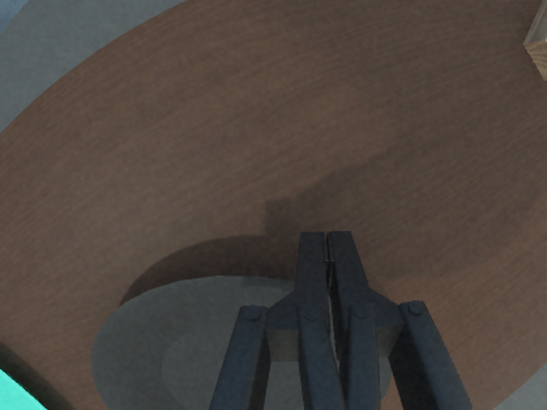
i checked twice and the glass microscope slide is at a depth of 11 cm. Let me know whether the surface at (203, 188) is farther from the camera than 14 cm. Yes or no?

no

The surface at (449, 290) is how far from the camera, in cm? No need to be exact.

15 cm

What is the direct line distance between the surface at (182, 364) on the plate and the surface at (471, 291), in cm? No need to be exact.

18 cm

